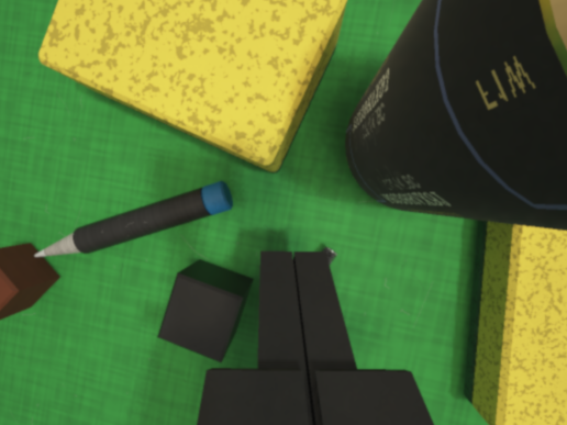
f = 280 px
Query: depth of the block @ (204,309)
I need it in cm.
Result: Roughly 12.1 centimetres.
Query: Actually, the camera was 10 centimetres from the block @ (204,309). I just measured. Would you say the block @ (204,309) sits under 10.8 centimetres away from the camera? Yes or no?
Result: Yes.
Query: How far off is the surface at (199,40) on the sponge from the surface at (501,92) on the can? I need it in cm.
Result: Roughly 8.7 centimetres.
